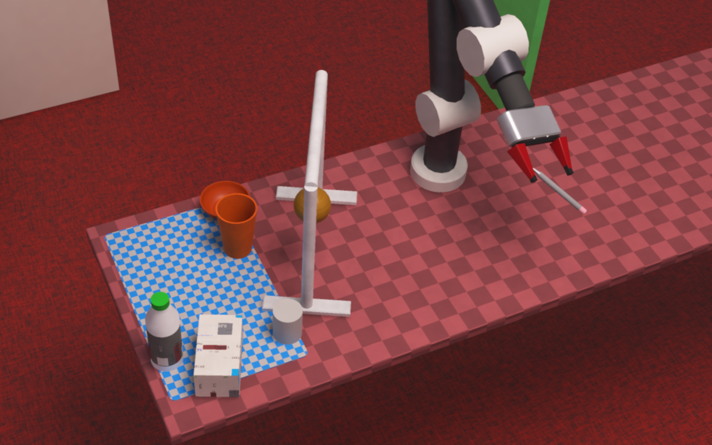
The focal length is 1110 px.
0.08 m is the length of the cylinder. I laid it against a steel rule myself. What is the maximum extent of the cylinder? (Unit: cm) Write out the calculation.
True size: about 8.0 cm (given)
No estimate is needed, so the answer is 8.0 cm.
